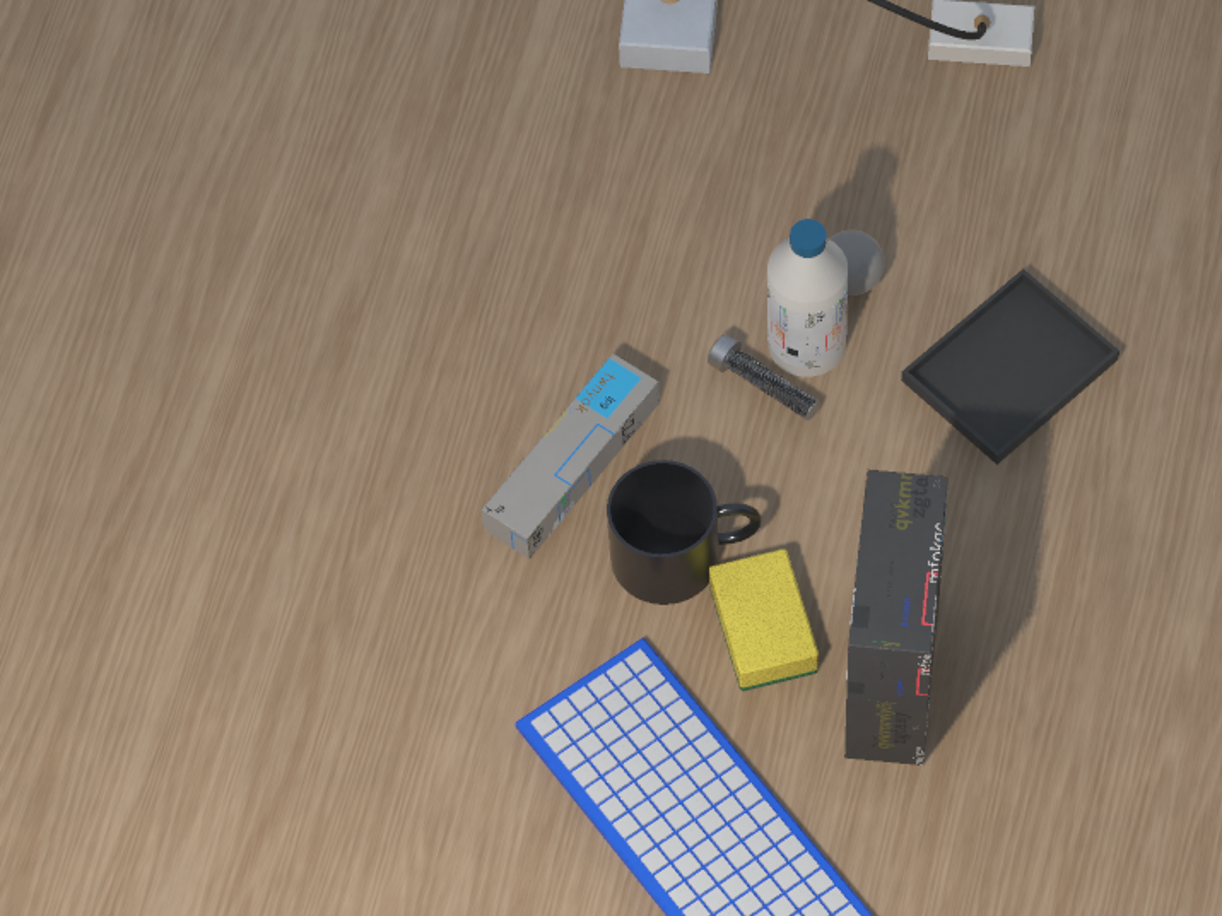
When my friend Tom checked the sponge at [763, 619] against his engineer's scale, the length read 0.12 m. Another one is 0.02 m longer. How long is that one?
That would be 0.14 m.

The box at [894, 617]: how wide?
0.07 m wide.

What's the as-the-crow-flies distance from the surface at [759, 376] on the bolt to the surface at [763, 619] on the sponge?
I get 0.26 m.

